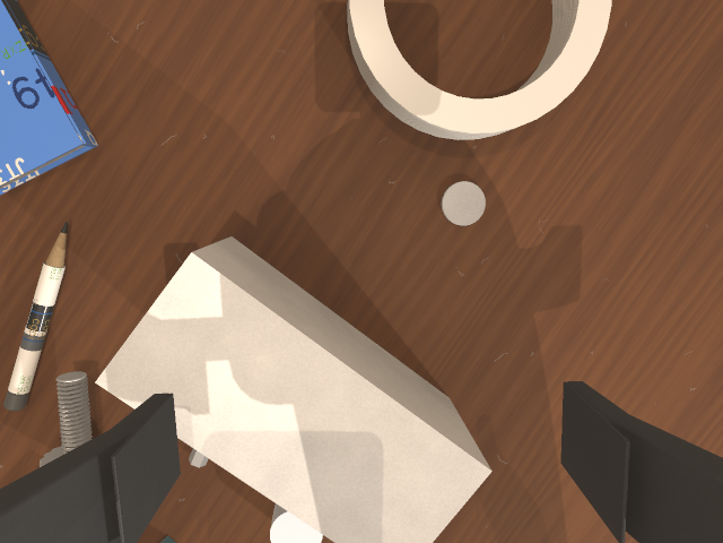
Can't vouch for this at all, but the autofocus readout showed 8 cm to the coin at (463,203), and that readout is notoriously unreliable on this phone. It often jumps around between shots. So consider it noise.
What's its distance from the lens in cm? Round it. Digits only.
23
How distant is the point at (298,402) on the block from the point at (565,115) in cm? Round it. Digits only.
17
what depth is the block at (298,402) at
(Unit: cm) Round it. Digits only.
17
